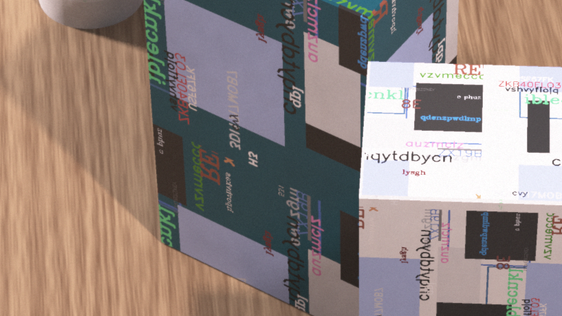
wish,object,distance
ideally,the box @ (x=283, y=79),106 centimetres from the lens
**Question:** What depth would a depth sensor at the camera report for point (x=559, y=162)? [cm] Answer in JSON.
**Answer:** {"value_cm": 84}

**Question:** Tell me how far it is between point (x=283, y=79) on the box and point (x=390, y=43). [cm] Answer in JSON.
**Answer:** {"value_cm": 4.5}

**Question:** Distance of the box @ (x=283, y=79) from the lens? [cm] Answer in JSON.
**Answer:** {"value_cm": 98}

